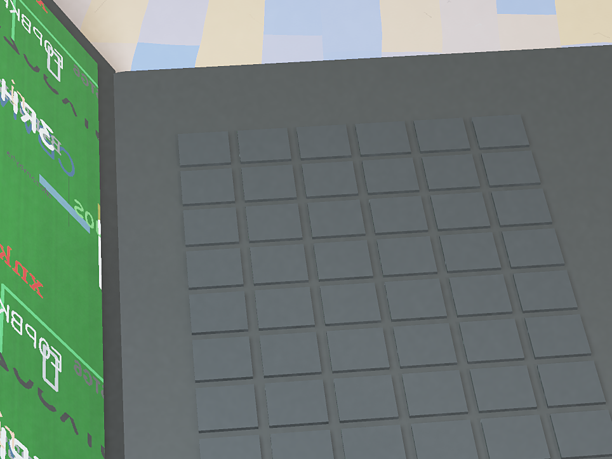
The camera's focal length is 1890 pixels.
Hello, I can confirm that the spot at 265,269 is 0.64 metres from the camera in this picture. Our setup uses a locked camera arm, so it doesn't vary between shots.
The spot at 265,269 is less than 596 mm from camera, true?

No

